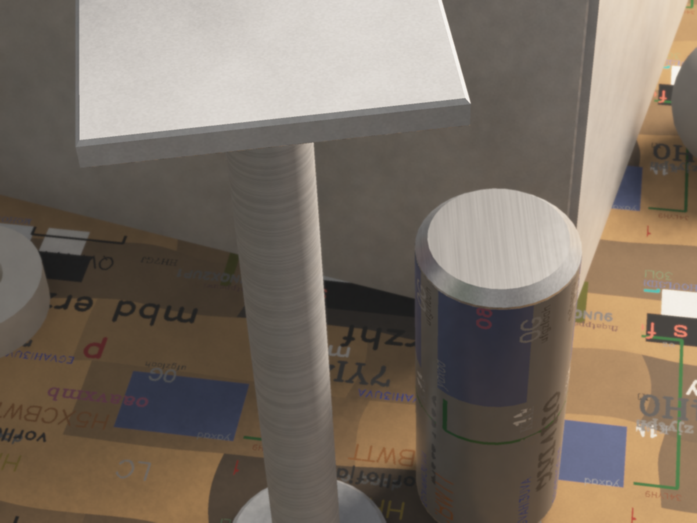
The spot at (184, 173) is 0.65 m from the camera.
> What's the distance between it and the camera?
Based on your figure, 0.65 m.
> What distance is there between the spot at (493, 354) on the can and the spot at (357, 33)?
0.165 m
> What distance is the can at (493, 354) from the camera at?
0.487 m from the camera.
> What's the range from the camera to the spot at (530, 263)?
The depth is 0.478 m.
